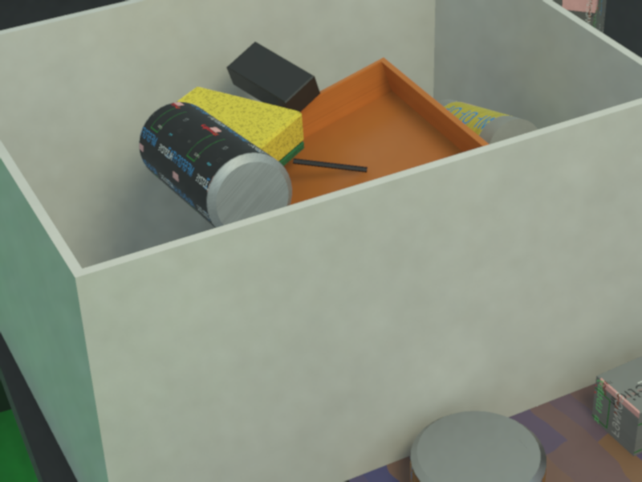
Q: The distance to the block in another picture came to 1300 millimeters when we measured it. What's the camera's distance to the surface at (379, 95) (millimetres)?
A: 1009 millimeters
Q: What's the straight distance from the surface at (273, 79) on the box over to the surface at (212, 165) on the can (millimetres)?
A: 201 millimeters
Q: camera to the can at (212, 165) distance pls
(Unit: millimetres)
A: 795 millimeters
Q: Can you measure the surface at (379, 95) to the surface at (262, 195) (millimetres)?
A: 238 millimeters
